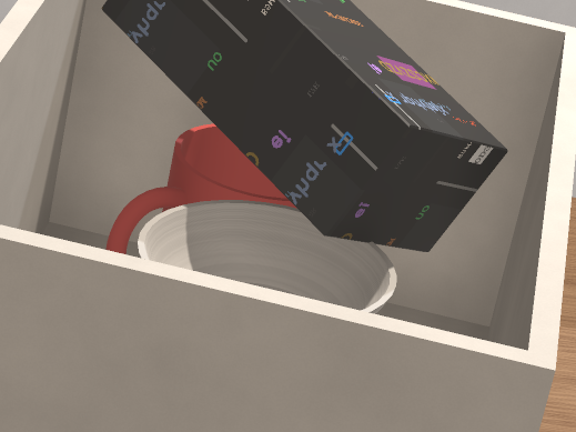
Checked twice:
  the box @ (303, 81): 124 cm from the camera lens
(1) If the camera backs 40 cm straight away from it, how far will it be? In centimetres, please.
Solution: 164
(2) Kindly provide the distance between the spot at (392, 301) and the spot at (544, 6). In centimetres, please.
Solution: 33.1
